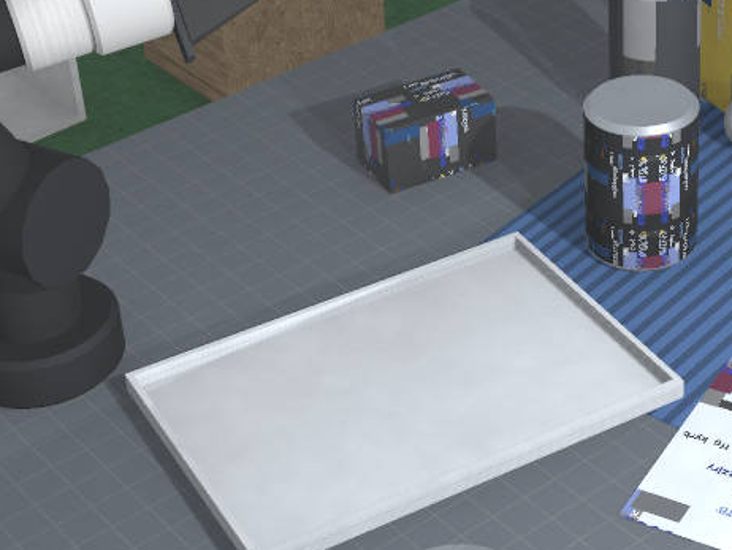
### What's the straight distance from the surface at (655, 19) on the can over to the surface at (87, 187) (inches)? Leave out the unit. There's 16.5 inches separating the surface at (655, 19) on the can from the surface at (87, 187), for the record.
16.5

